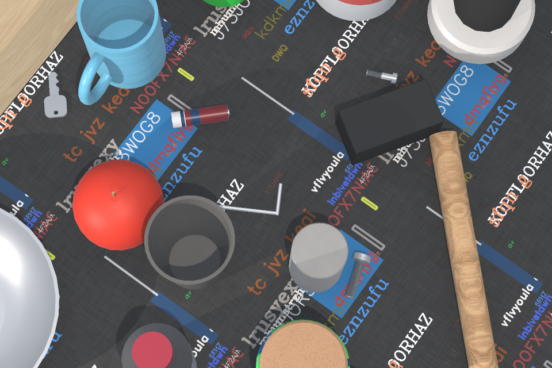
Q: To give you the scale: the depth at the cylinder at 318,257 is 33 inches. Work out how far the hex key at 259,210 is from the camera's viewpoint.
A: 35.7 inches.
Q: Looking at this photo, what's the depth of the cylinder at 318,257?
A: 33 inches.
